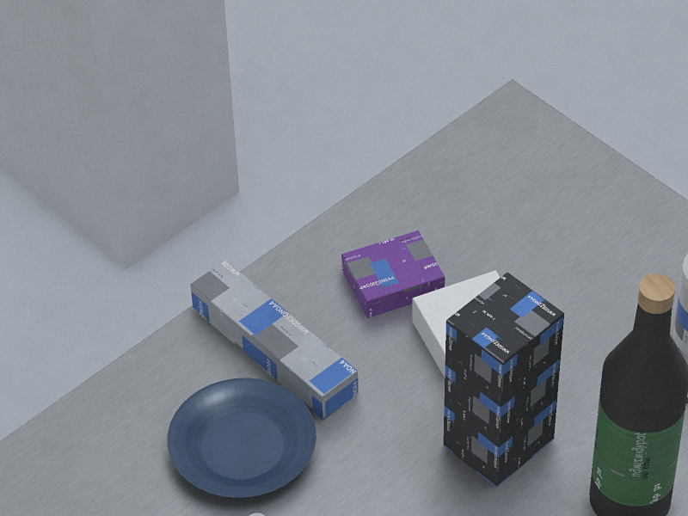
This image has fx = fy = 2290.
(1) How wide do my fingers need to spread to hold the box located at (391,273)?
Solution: ~0.09 meters
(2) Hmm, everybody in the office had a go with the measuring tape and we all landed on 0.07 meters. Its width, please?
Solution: 0.07 meters
